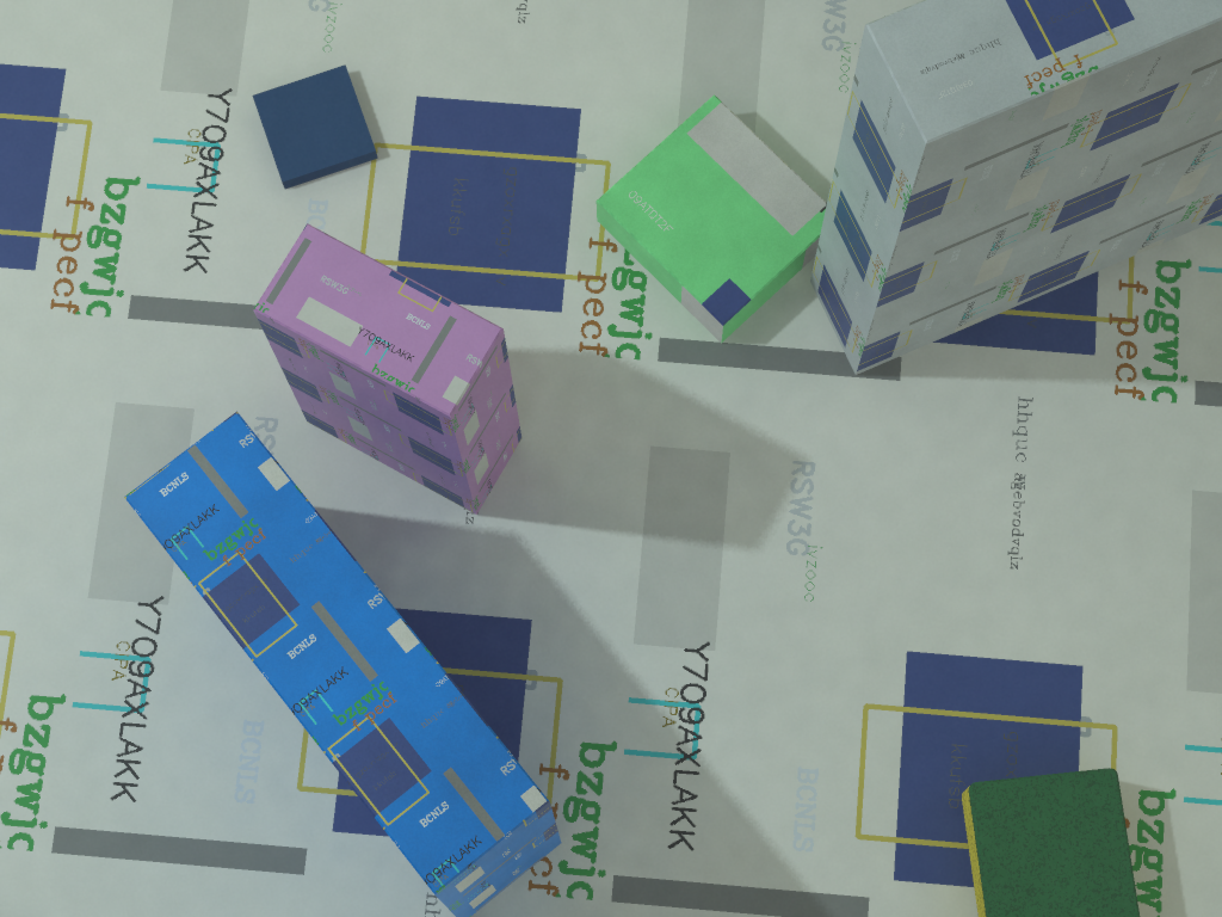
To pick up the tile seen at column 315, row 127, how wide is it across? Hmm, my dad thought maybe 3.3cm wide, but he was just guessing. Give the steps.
Distance from the camera: about 117.6 cm
Opposite edges: (269, 142), (361, 111)
Span in pixels = sqrt((361 - 269)^2 + (142 - 111)^2) = 97 px
Focal length: about 2460 px
Actual span = distance from the camera * span in pixels / focal length = 117.6 * 97 / 2460 = 4.6 cm
